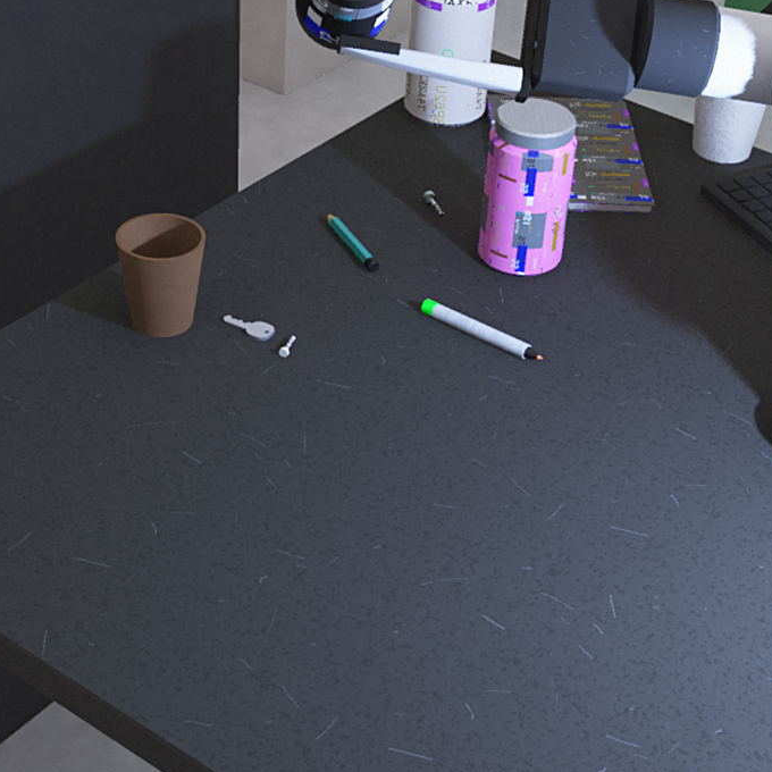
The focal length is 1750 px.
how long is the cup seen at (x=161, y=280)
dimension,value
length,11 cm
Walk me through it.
Real size = 11.0 cm (your figure)
So the length is 11.0 cm.
